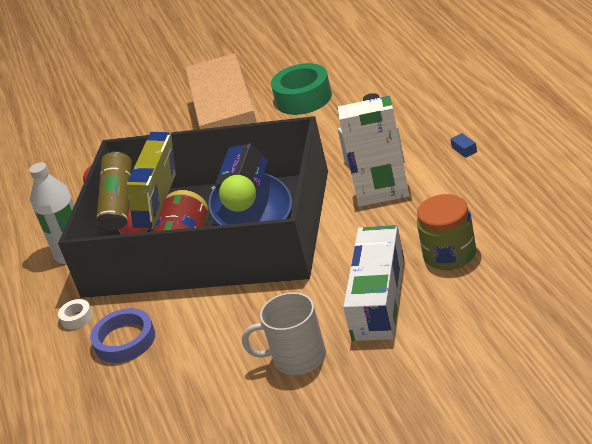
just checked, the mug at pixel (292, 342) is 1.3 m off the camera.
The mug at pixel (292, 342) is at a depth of 1.3 m.
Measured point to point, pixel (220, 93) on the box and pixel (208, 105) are 0.03 m apart.
